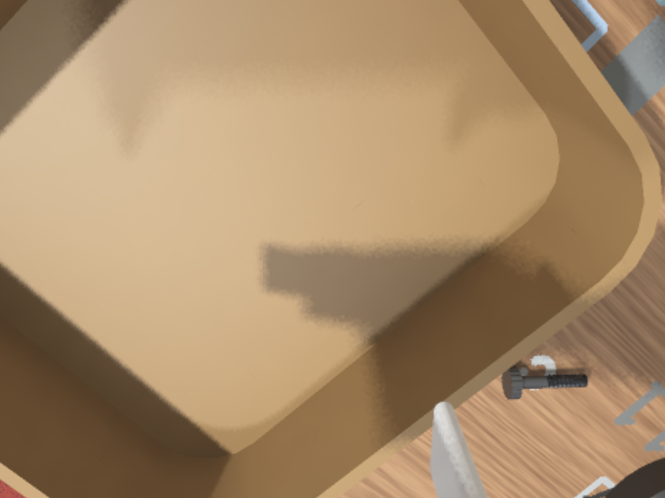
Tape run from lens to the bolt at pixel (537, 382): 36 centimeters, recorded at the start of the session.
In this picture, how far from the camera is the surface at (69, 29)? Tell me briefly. 28.6 centimeters from the camera.
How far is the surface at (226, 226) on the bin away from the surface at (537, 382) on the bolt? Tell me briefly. Straight line: 19.5 centimeters.
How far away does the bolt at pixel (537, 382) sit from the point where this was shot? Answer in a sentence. That's given as 36 centimeters.
